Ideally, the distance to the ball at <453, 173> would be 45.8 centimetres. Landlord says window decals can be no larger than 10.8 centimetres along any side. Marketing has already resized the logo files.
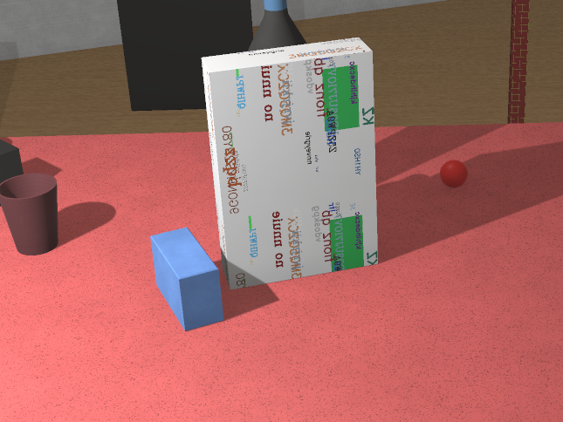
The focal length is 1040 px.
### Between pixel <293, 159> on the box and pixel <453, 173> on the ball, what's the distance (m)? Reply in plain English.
About 0.342 m apart.

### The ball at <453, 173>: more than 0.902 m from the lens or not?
yes

